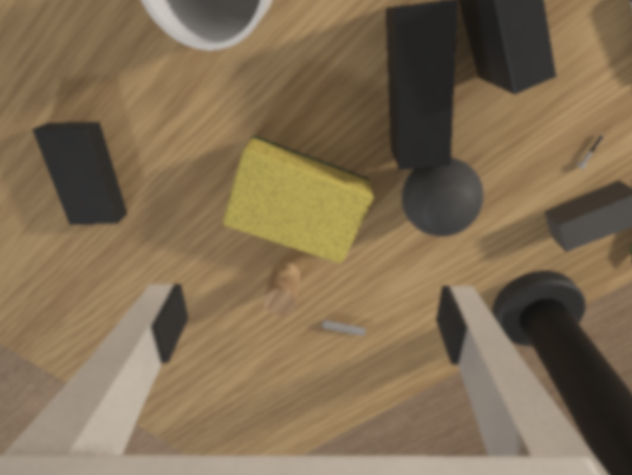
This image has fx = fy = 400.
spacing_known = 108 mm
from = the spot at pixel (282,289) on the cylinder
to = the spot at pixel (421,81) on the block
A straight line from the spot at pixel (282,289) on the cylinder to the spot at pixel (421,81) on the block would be 108 mm long.
